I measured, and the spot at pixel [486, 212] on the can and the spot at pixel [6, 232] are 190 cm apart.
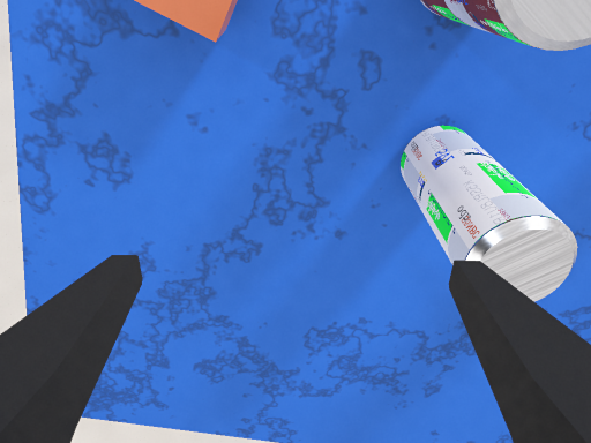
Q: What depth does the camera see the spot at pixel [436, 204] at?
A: The camera is 30.8 cm from the spot at pixel [436, 204].
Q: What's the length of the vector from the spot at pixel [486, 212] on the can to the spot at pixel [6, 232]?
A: I get 190 cm.
